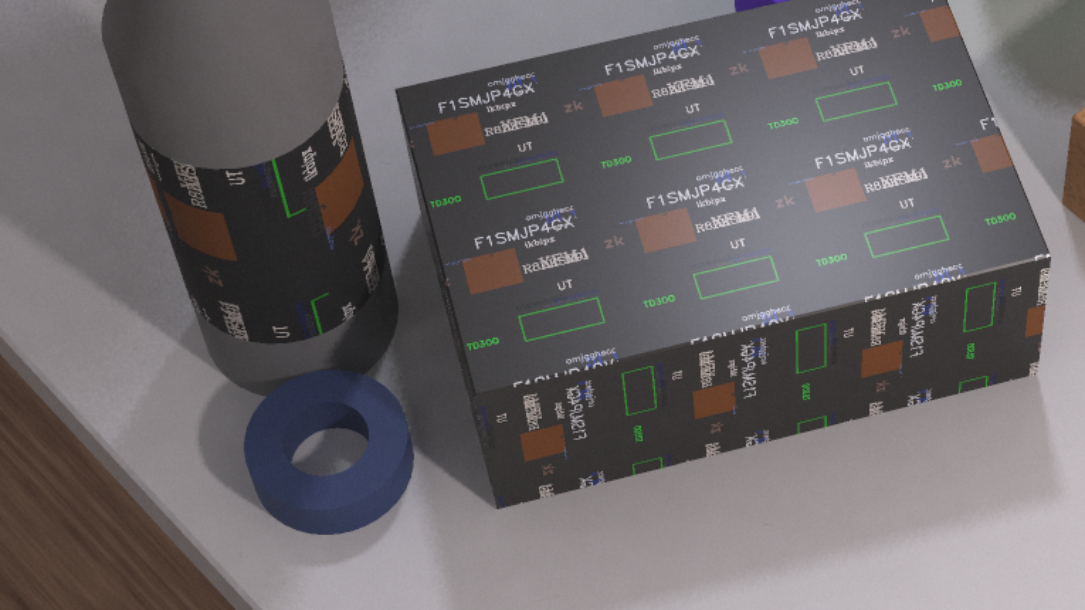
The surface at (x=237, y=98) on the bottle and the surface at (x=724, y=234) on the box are 18.9 centimetres apart.
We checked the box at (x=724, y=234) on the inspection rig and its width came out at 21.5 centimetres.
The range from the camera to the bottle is 92.4 centimetres.
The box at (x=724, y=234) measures 21.5 centimetres across.
